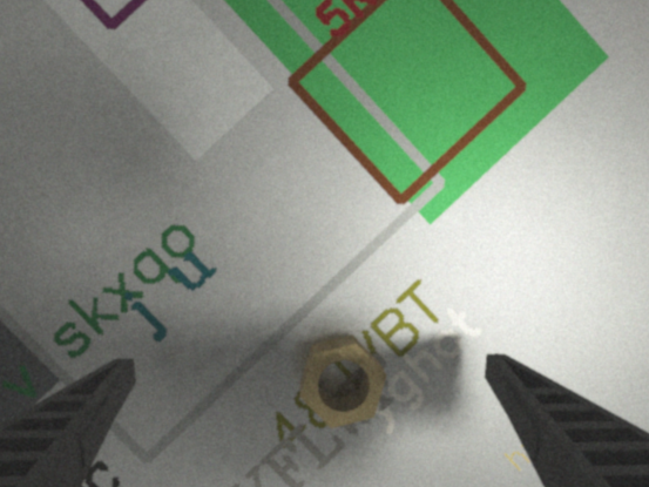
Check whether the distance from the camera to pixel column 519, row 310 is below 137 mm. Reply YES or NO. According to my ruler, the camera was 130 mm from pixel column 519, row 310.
YES
